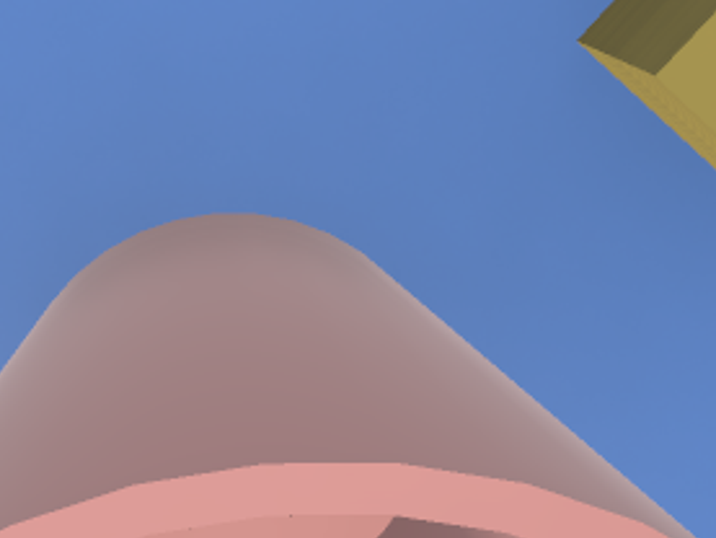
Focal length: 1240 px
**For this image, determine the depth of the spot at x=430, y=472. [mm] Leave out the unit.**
65

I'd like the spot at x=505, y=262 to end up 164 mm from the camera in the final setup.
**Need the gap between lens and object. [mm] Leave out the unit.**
158

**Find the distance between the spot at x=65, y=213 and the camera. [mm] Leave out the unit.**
148

